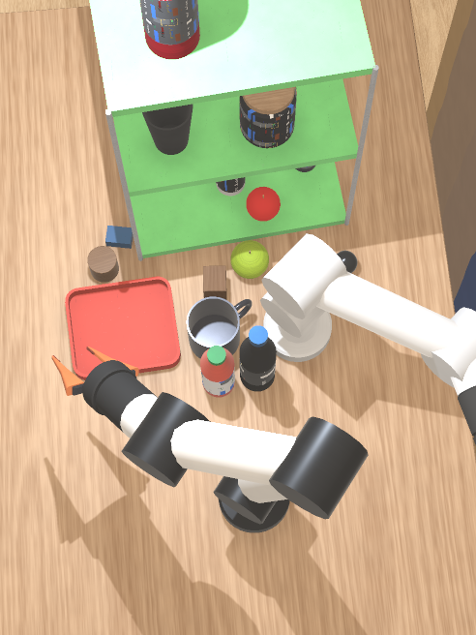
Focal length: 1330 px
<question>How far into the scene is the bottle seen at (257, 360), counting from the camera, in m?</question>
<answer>2.12 metres.</answer>
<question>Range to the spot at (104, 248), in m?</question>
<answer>2.3 metres.</answer>
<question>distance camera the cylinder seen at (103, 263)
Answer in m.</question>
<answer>2.29 metres.</answer>
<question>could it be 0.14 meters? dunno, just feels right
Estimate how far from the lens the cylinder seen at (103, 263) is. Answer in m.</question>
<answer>2.29 metres.</answer>
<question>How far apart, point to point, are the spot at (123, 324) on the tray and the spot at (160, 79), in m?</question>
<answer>0.6 metres.</answer>
